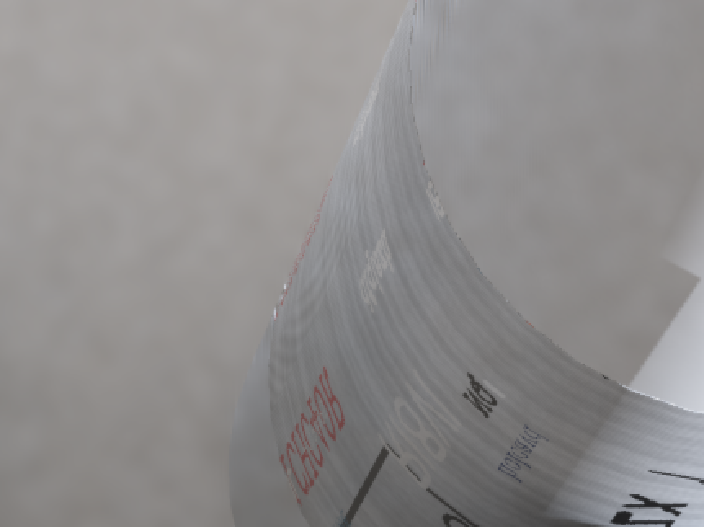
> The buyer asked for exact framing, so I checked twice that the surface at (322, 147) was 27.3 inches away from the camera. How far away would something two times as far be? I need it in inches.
54.6 inches
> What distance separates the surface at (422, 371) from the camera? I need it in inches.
~22.2 inches
